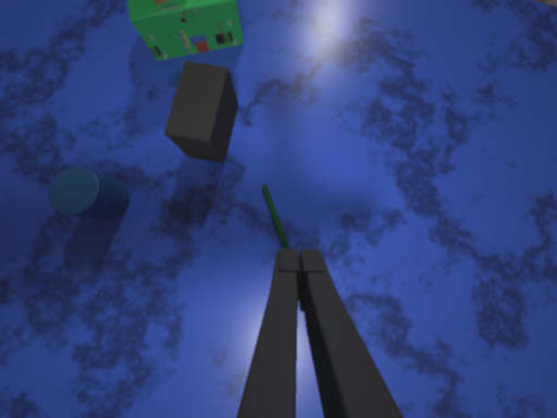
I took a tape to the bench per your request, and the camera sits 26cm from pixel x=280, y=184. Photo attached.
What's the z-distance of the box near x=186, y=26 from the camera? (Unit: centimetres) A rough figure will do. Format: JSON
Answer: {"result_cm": 25}
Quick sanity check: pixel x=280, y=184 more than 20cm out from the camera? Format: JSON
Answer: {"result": true}
